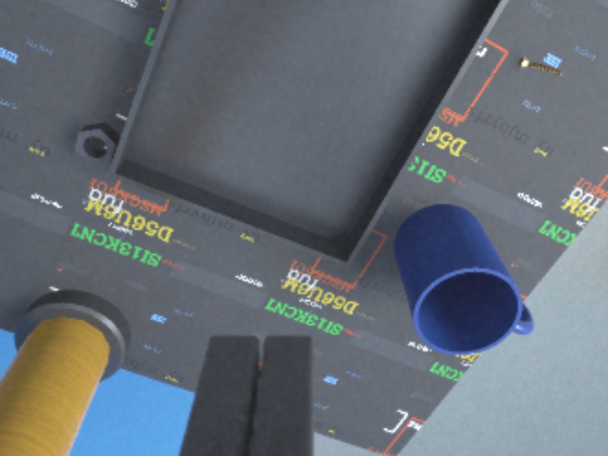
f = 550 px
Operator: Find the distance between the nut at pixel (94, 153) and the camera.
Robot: The depth of the nut at pixel (94, 153) is 39.8 centimeters.
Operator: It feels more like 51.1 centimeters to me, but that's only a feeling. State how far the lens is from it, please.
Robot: The camera is separated from the nut at pixel (94, 153) by 39.8 centimeters.
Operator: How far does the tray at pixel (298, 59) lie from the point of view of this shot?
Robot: The tray at pixel (298, 59) is at a depth of 36.8 centimeters.
